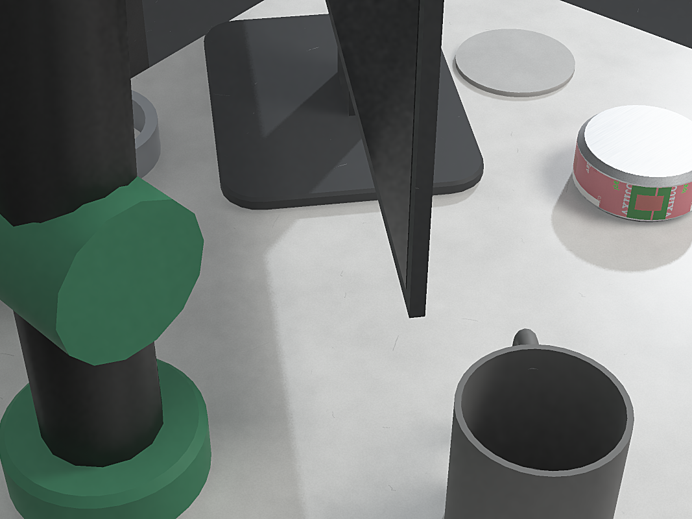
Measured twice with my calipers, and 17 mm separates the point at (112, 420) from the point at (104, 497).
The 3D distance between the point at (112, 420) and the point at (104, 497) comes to 17 mm.
